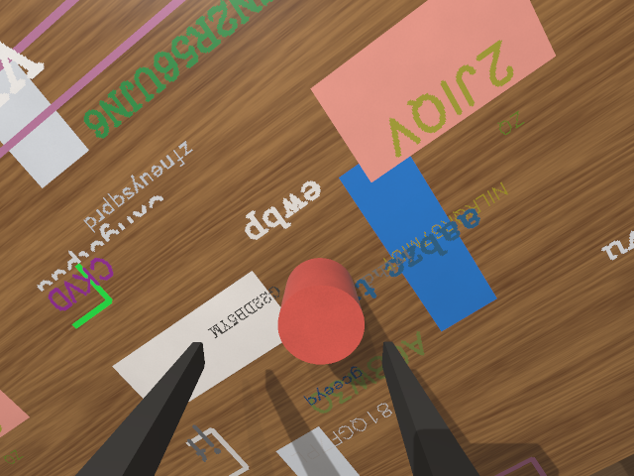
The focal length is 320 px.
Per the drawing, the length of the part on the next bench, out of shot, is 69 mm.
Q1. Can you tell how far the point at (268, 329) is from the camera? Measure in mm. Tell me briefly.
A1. It's 195 mm away.

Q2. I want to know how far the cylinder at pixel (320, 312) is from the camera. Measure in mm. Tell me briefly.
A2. 147 mm or so.

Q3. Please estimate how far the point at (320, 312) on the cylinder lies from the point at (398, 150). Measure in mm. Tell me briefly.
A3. ~93 mm

